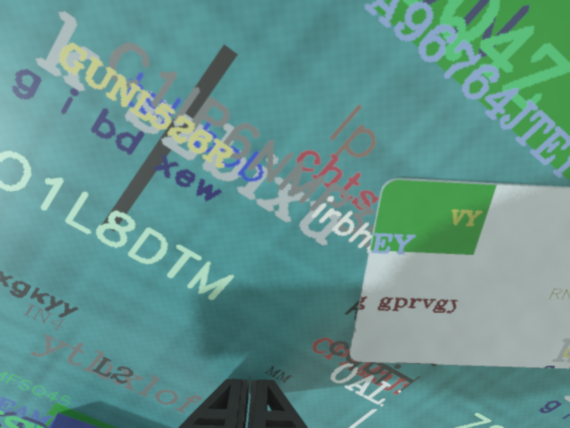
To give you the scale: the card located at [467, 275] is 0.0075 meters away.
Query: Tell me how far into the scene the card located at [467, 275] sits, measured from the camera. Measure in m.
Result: I think there's been a mix-up: it looks like 0.116 meters, not 0.0075 meters.
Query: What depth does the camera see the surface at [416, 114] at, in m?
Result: 0.096 meters
